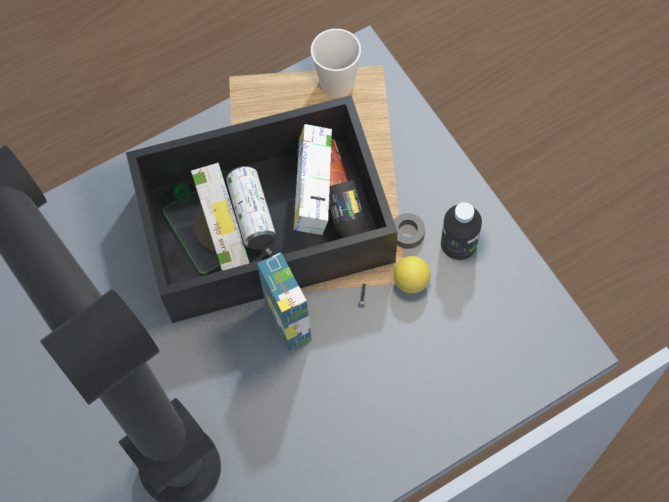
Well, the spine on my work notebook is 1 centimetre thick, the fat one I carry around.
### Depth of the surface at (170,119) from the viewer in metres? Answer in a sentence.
In camera coordinates, the surface at (170,119) has a depth of 3.09 m.

